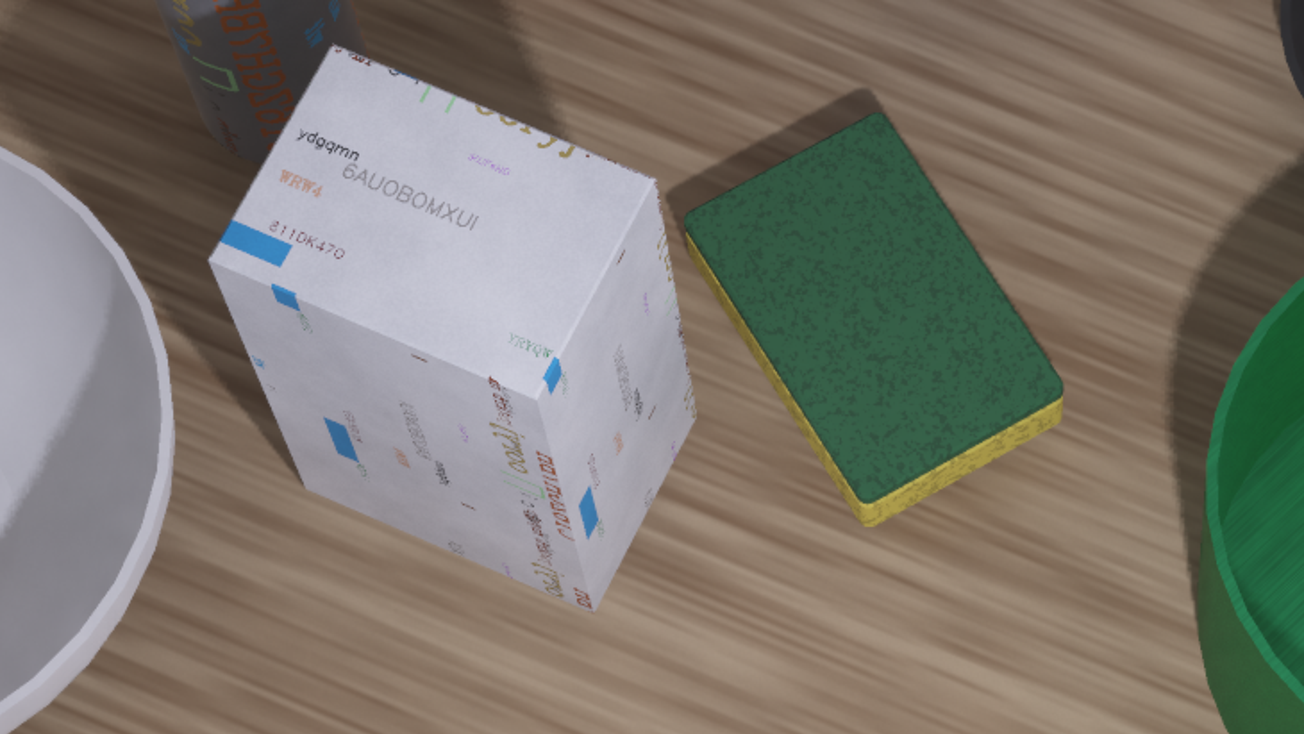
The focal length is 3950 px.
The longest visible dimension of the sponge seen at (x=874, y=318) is 108 mm.
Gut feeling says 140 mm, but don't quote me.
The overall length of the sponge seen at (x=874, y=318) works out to 108 mm.
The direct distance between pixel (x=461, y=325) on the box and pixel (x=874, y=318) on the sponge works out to 176 mm.
